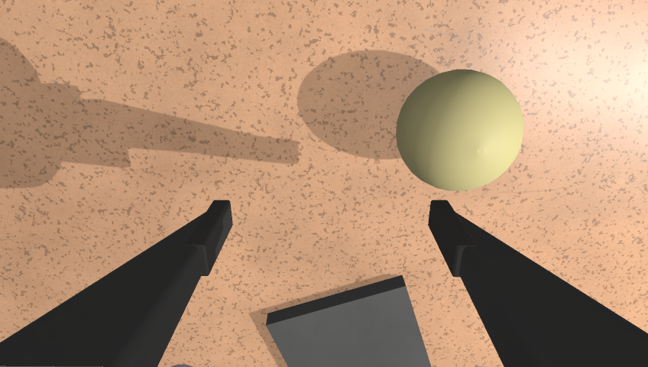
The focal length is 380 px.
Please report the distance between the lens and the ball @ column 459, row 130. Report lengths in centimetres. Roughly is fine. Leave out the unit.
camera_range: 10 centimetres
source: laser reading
10
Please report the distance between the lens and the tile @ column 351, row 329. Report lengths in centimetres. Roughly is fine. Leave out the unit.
17
